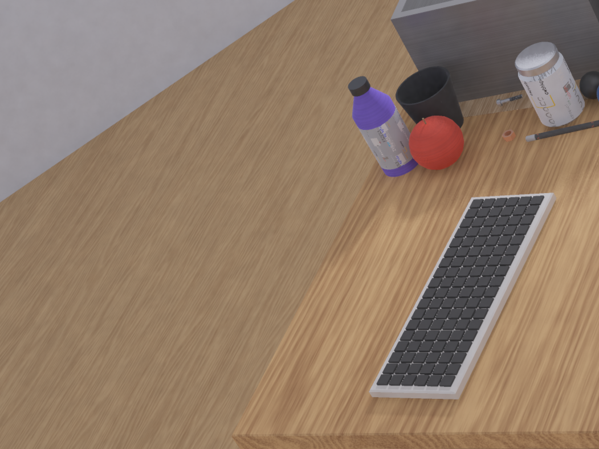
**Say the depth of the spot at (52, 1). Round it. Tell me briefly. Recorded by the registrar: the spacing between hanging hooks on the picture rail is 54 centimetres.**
483 centimetres or so.

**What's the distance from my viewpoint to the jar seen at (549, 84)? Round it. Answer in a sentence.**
The jar seen at (549, 84) sits about 239 centimetres away.

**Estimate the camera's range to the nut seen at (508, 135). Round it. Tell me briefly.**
Roughly 247 centimetres from the viewpoint.

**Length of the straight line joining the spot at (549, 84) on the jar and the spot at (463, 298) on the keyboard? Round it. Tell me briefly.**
Approximately 36 centimetres.

